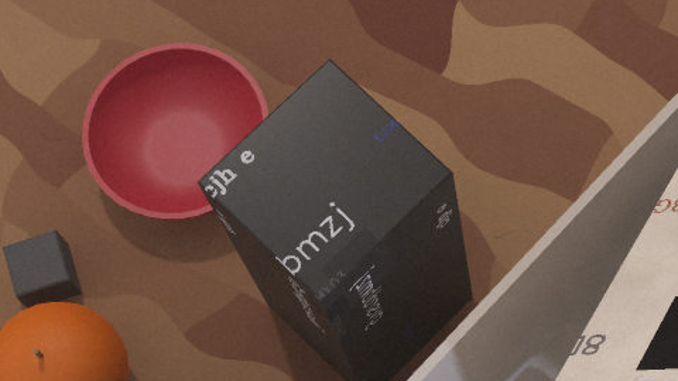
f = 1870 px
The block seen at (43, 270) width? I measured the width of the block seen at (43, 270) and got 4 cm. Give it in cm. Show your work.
True size = 4.0 cm (from the question)
Answer: 4.0 cm
